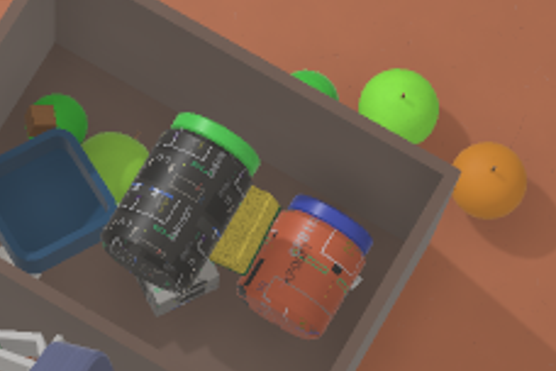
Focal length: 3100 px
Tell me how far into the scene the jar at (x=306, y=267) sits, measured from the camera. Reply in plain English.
It's roughly 2.57 m from the lens.
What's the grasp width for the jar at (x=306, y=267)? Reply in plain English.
About 0.08 m across.
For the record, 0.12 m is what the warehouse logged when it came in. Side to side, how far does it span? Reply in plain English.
0.12 m
